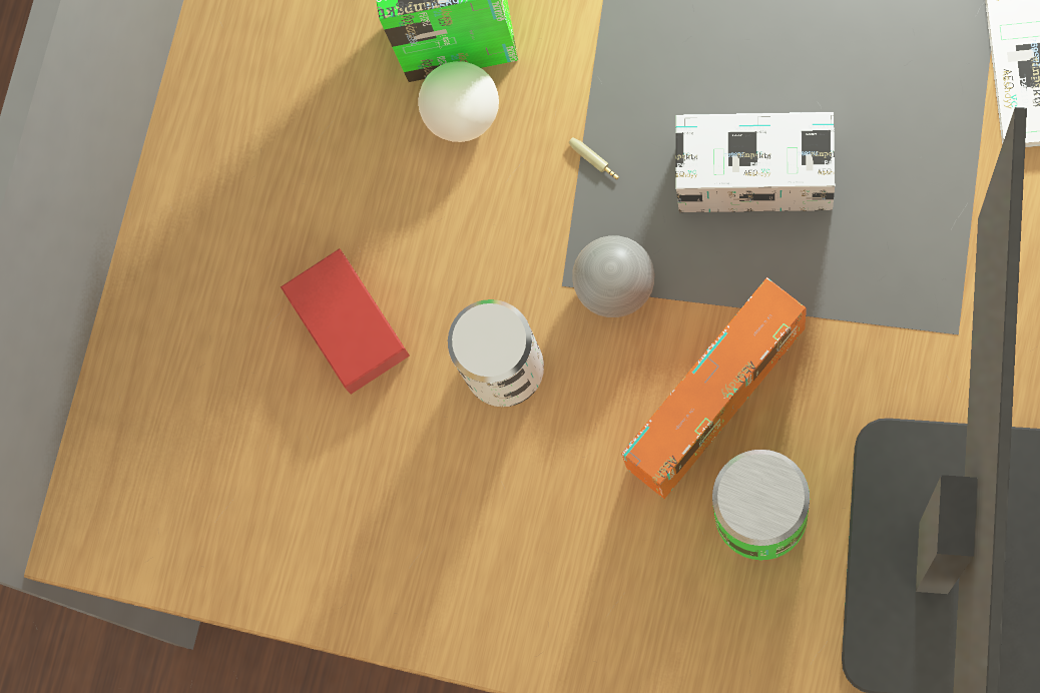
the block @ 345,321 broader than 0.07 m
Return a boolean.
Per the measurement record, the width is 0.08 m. True
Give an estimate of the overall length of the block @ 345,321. 0.15 m
